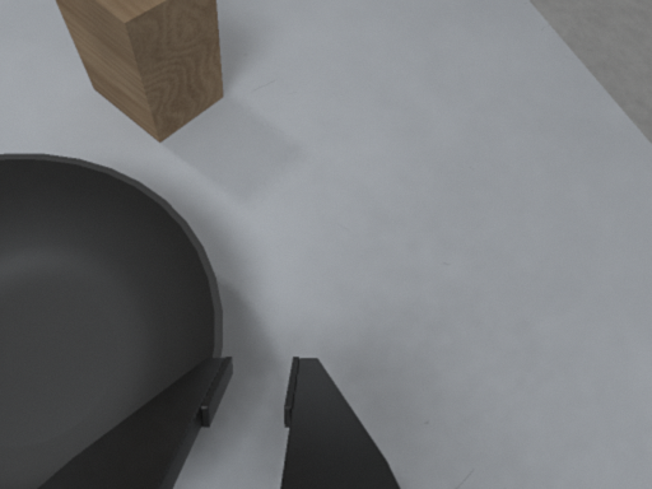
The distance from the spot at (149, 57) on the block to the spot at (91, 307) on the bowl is 116 millimetres.
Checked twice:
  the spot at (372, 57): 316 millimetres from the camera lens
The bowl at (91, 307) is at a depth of 206 millimetres.
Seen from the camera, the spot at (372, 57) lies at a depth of 316 millimetres.
